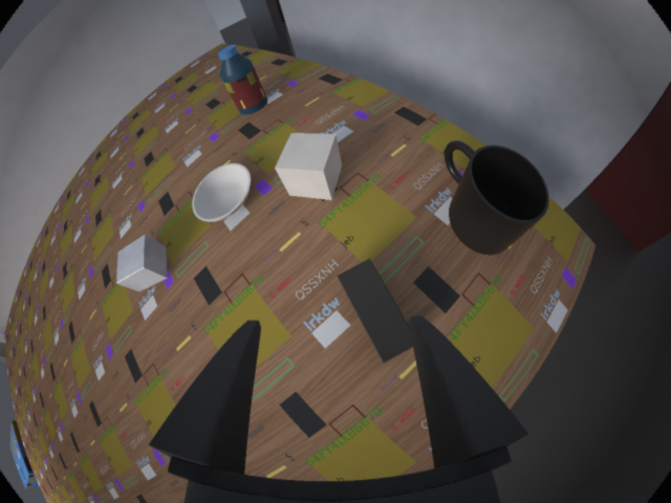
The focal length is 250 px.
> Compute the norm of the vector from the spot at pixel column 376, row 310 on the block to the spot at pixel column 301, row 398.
0.12 meters
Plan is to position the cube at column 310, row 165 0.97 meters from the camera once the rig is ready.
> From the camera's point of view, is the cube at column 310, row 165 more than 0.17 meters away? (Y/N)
Y
